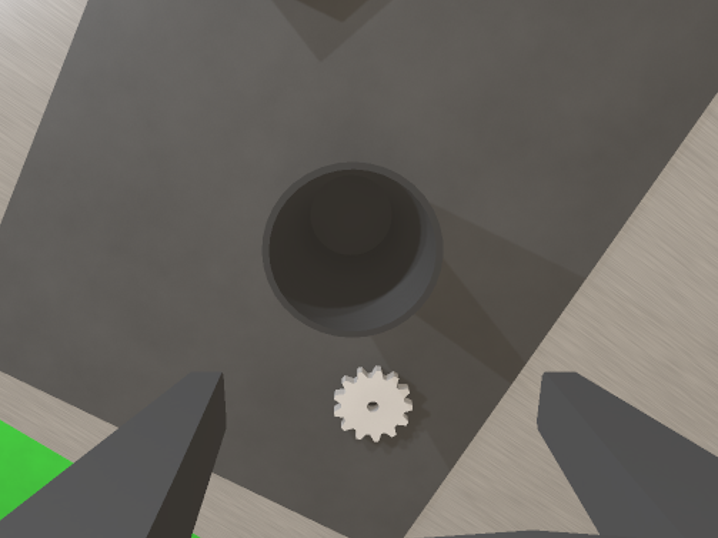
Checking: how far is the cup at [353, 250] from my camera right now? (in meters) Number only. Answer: 0.314
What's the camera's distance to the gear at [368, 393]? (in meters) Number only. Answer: 0.337
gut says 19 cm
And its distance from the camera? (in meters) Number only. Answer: 0.337
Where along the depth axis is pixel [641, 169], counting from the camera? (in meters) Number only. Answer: 0.308
